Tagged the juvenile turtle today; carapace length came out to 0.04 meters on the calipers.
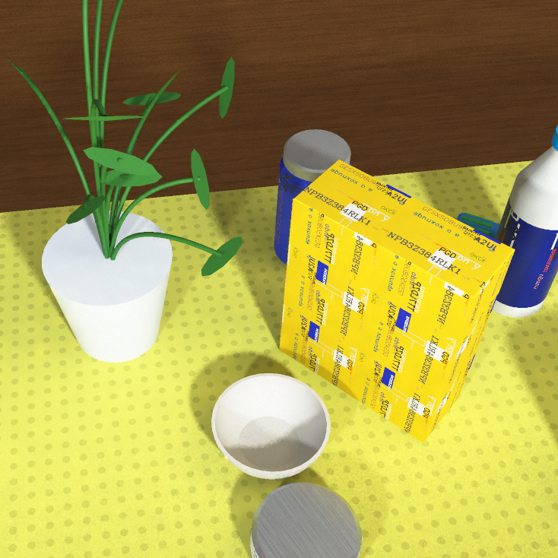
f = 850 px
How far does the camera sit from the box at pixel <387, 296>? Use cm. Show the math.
Real size: about 17.3 cm
Opposite edges: (288, 253), (476, 350)
Size in the image = sqrt((476 - 288)^2 + (350 - 253)^2) = 212 px
Distance from the camera = focal length * real size / size in the image = 850 * 17.3 / 212 = 69.4 cm
